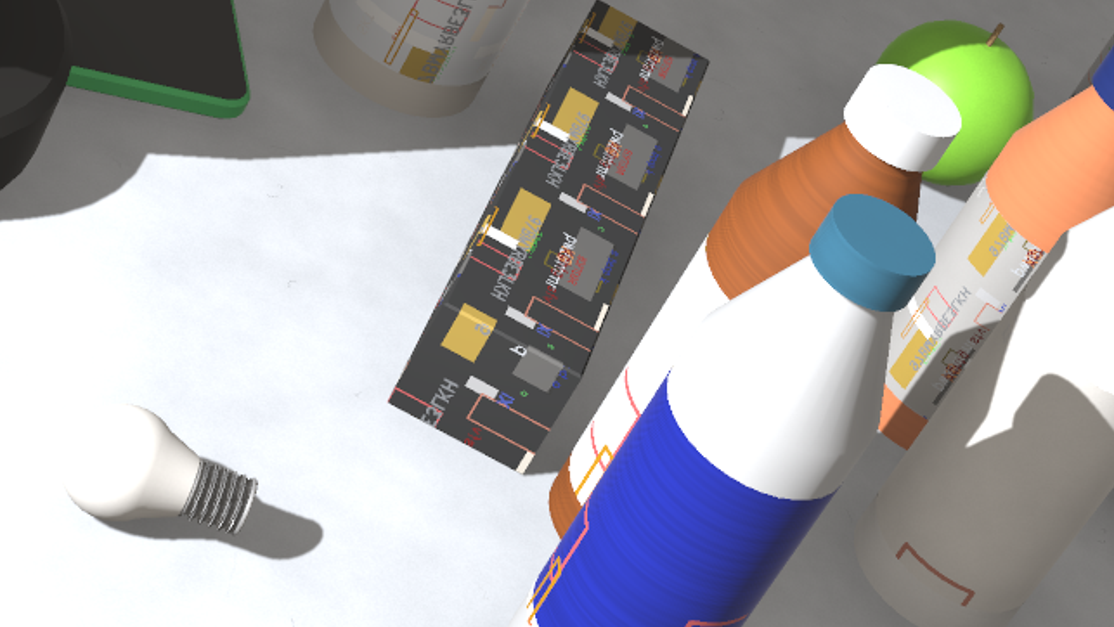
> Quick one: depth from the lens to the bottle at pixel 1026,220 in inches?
I'd estimate 35.7 inches.
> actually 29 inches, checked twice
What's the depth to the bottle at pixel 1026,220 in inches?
Depth: 29 inches.
